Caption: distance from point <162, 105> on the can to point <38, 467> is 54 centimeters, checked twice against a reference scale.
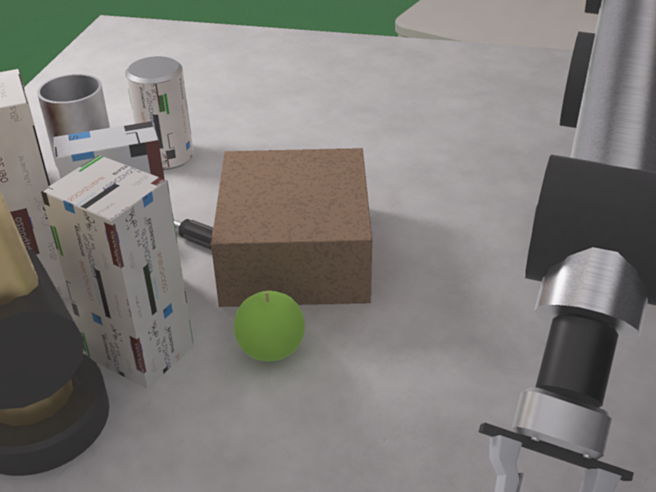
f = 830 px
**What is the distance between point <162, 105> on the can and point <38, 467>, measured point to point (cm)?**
54 centimeters

